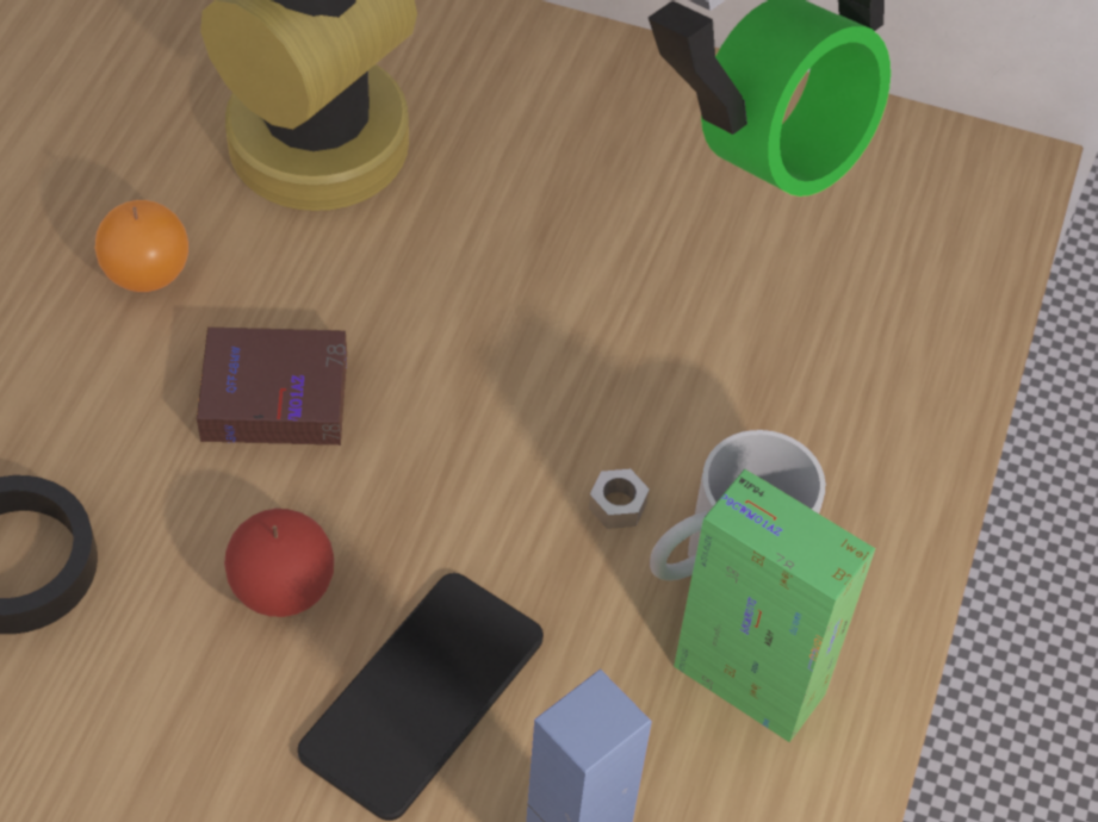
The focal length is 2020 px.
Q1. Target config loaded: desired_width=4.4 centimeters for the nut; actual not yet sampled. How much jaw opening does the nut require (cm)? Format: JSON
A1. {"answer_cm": 3.5}

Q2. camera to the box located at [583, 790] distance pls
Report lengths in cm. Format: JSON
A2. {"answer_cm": 97.5}

